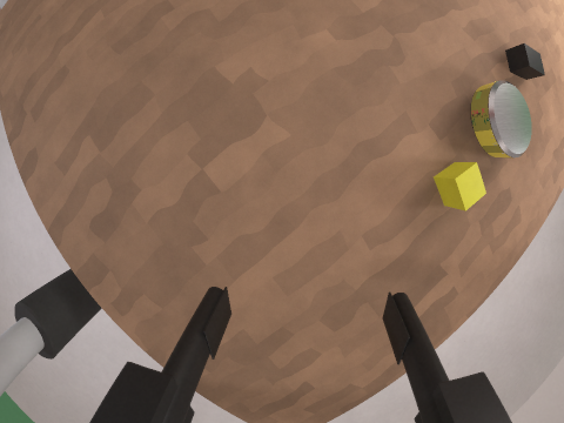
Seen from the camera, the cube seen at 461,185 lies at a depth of 17.2 centimetres.
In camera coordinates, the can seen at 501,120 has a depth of 16.1 centimetres.
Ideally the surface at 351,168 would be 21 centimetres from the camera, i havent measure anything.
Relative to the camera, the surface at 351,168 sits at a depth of 19.8 centimetres.
